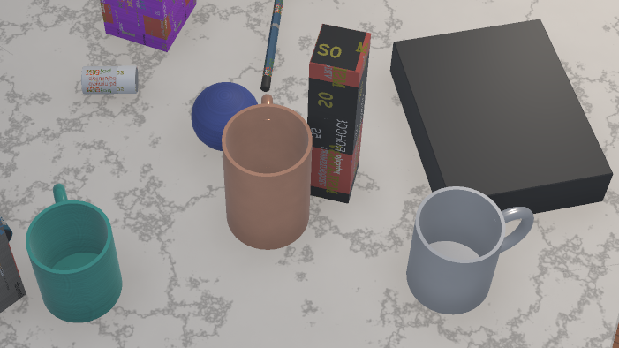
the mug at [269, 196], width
2.7 inches
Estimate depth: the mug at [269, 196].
36.1 inches
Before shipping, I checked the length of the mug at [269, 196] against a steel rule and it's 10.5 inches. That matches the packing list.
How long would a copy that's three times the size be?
31.5 inches
